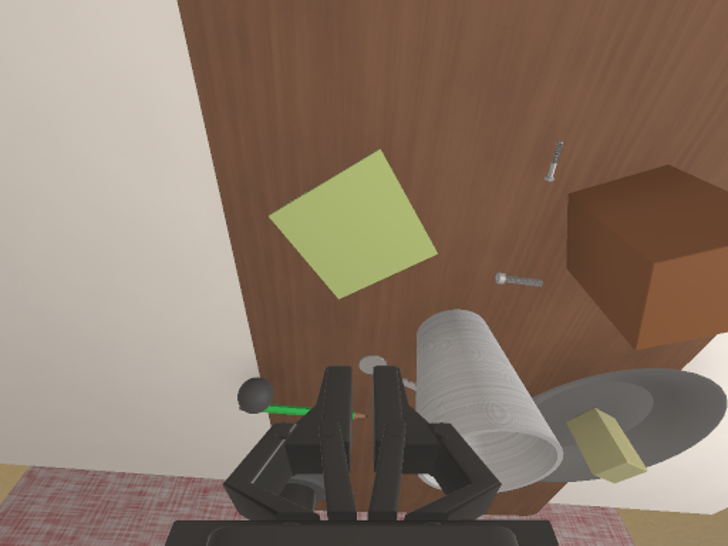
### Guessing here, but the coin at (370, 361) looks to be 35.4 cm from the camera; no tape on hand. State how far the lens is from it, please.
Approximately 28.5 cm.

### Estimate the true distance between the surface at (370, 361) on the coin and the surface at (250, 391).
Approximately 10.4 cm.

